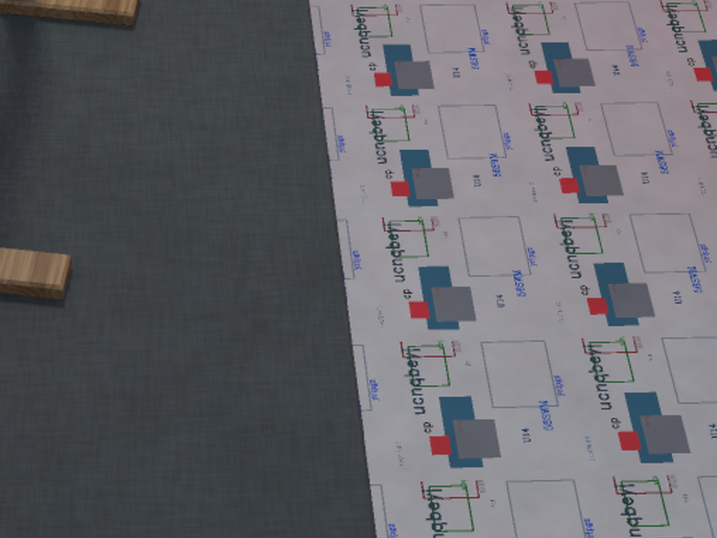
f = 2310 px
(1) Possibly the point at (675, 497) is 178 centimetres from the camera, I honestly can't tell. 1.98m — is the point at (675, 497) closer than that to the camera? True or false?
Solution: false
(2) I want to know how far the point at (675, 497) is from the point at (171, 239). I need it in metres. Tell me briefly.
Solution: A string stretched from the point at (675, 497) to the point at (171, 239) would measure 1.19m.
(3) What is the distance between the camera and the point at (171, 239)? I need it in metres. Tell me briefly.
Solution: Measured from the camera, the point at (171, 239) is 1.41m away.
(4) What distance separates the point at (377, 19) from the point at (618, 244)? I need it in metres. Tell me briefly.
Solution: Taking depth into account, the point at (377, 19) and the point at (618, 244) are 0.5m apart.
